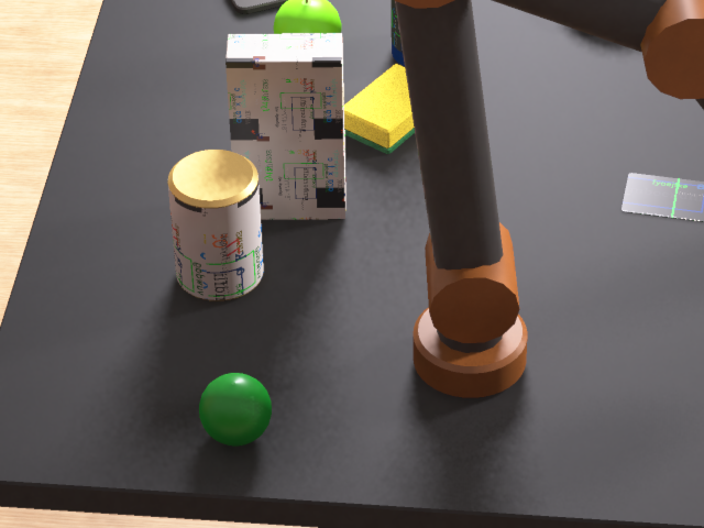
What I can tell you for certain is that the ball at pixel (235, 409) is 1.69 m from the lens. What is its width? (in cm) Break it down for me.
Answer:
Distance from the camera ≈ 169.0 cm (from the question)
Edge pixels: (199, 409), (271, 409)
Span in the image = 271 - 199 = 72 px
Focal length ≈ 2330 px
Physical span = distance from the camera × span in the image / focal length = 169.0 × 72 / 2330 = 5.2 cm
